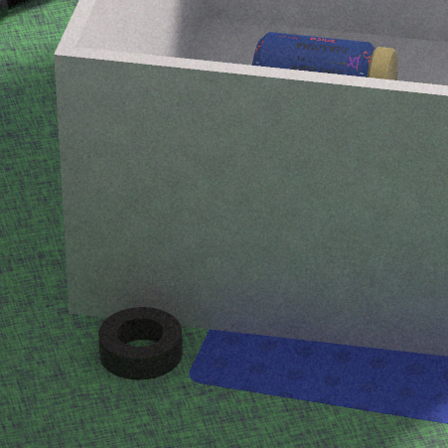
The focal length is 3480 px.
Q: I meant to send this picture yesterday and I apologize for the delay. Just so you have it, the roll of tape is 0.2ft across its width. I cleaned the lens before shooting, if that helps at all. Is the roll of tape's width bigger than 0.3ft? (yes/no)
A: no
